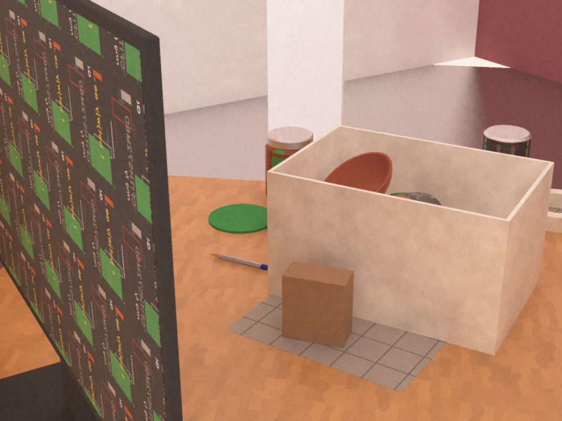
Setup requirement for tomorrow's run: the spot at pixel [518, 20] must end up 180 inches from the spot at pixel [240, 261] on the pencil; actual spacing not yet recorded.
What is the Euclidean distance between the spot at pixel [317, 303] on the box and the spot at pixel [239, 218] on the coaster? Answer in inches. Measured point to point, the spot at pixel [317, 303] on the box and the spot at pixel [239, 218] on the coaster are 14.2 inches apart.
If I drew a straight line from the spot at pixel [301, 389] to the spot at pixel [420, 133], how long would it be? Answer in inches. The distance from the spot at pixel [301, 389] to the spot at pixel [420, 133] is 142.8 inches.
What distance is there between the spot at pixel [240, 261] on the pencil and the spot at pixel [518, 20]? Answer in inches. The spot at pixel [240, 261] on the pencil and the spot at pixel [518, 20] are 184 inches apart.
